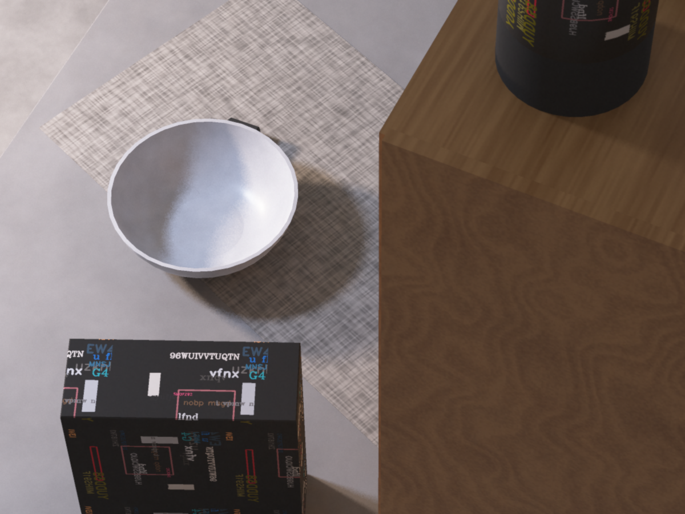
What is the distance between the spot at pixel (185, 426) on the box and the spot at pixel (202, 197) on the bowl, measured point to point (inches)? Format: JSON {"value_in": 14}
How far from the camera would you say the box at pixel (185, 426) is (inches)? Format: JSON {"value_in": 58.9}
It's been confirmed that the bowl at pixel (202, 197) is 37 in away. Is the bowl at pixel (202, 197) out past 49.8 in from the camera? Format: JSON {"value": false}
